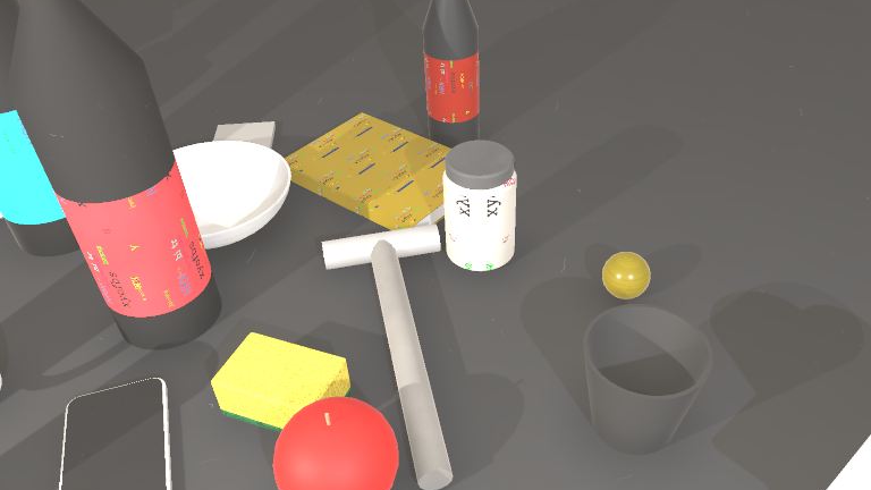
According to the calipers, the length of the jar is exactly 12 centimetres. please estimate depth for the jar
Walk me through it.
True span ≈ 12.0 cm, as given
Endpoints: (479, 140), (479, 270)
Apparent span = 270 - 140 = 130 px
Focal length ≈ 740 px
Distance = focal length * true span / apparent span = 740 * 12.0 / 130 = 68.3 cm
